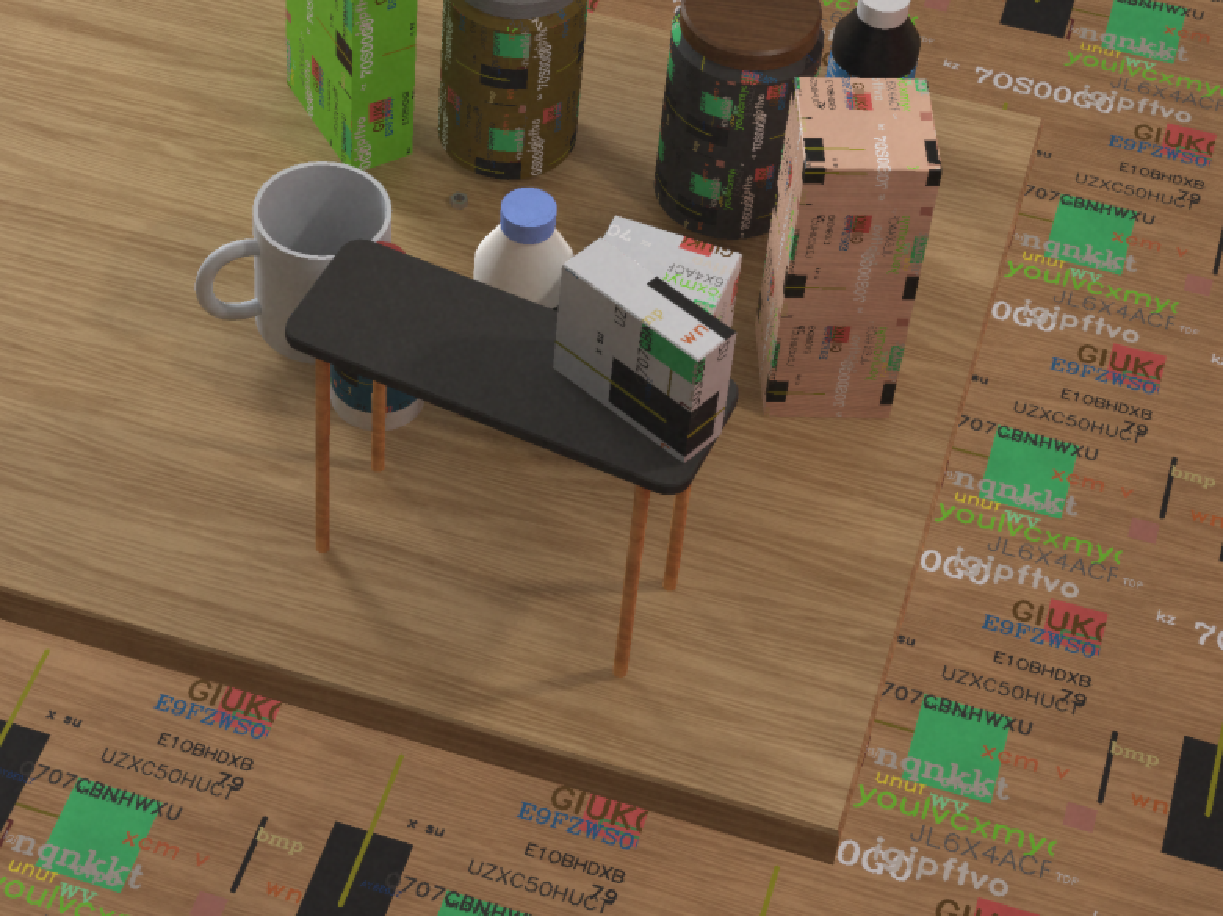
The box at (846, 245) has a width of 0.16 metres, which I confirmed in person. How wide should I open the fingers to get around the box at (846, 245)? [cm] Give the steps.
True size ≈ 16.0 cm (from the question)
There's nothing to calculate: the width is 16.0 cm.
